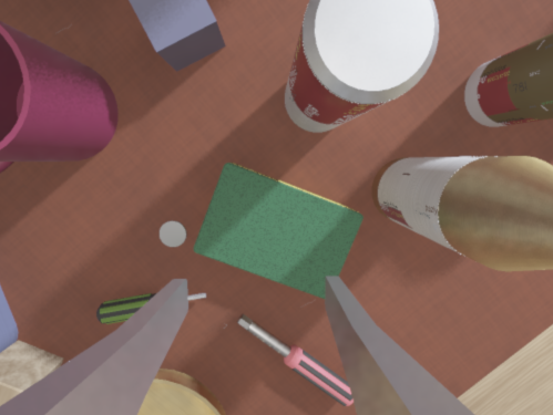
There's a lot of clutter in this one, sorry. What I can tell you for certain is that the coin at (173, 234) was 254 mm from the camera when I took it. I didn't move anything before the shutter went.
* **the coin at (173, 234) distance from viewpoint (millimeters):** 254
